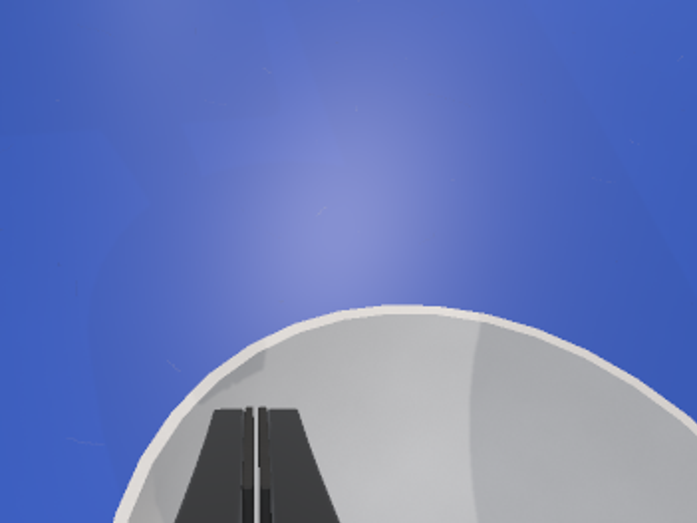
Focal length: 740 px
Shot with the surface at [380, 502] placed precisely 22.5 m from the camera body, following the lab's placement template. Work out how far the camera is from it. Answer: That 22.5 m doesn't fit this picture. I'd estimate 22.5 cm.
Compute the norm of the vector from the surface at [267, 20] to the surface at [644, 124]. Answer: Around 20.5 cm.
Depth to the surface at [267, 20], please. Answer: About 41.3 cm.
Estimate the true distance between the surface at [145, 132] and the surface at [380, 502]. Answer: 19.7 cm or so.
